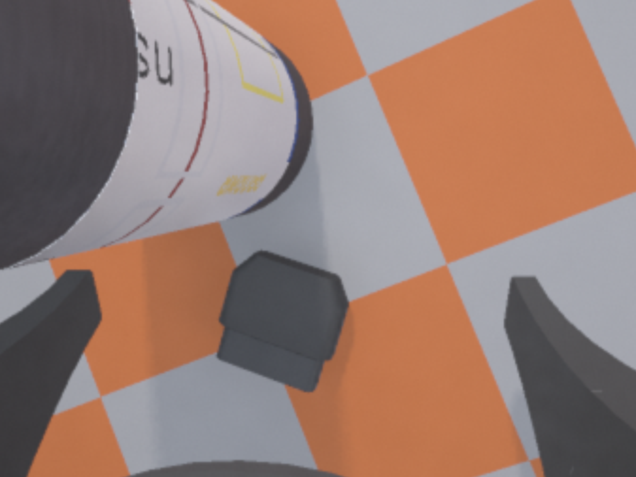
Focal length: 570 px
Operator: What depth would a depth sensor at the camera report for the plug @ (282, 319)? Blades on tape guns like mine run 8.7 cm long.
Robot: around 14.4 cm
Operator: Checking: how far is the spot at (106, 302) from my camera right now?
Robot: around 16.7 cm
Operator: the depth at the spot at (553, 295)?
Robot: around 13.9 cm
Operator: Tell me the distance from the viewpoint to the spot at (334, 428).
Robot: around 15.6 cm
